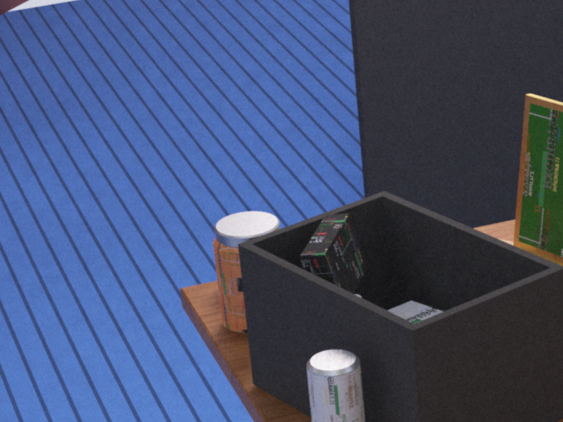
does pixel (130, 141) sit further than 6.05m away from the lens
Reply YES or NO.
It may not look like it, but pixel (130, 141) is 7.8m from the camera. YES
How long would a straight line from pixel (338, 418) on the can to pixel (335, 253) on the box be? 0.32m
